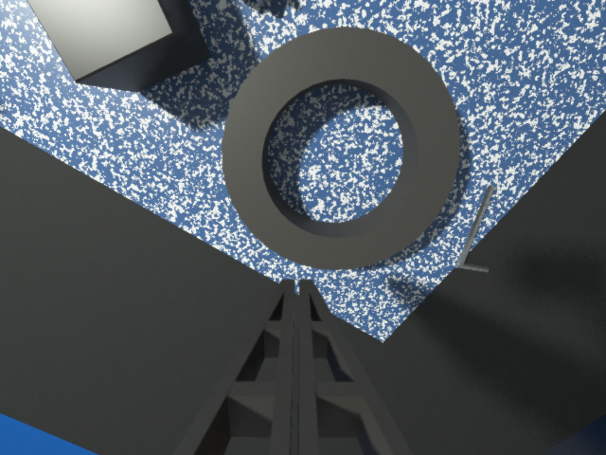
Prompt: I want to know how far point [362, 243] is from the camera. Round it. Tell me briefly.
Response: Point [362, 243] sits about 16 cm away.

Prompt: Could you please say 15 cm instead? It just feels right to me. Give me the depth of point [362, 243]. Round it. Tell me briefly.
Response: Estimated at 16 cm.

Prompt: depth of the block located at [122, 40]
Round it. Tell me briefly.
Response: Close to 11 cm.

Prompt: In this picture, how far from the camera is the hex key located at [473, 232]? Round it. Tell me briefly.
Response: About 17 cm.

